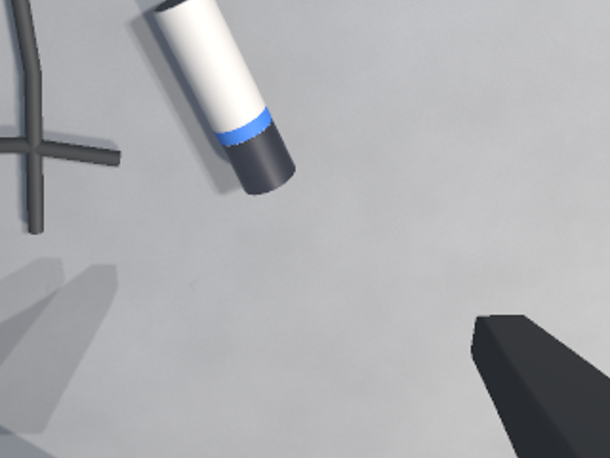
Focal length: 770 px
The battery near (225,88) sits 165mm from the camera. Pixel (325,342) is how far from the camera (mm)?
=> The distance from the camera to pixel (325,342) is 217mm.
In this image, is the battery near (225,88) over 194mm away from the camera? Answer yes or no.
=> no
